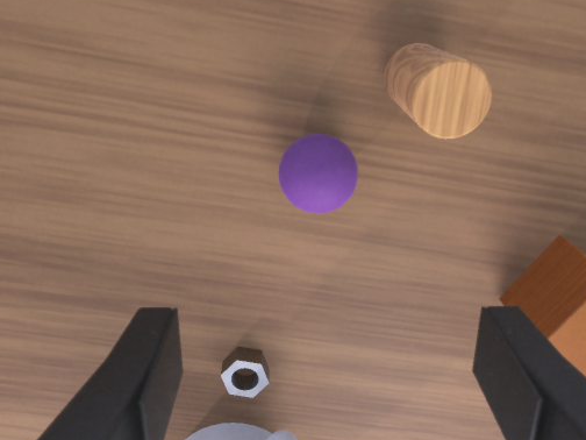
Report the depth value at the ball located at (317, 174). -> Approximately 25.4 cm
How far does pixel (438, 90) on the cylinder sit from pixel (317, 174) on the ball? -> Approximately 6.7 cm
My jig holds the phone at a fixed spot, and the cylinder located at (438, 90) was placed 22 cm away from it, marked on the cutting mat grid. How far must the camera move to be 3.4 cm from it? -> 18.6 cm
